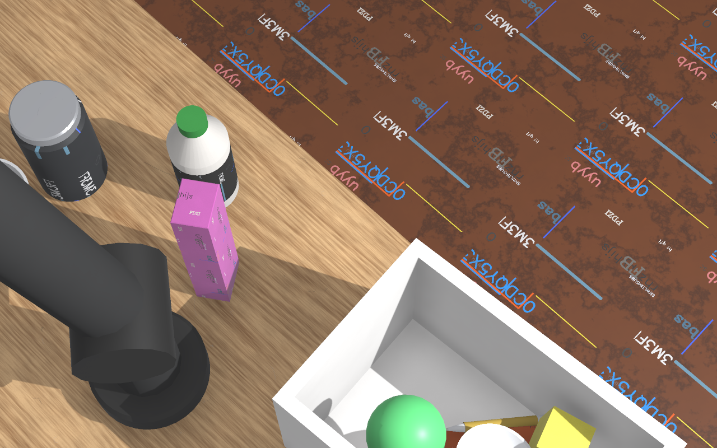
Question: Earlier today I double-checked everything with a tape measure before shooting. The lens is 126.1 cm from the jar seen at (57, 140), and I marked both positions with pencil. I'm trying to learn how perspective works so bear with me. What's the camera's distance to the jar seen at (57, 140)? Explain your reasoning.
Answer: Depth = 126.1 cm (your figure)
Answer: 126.1 cm
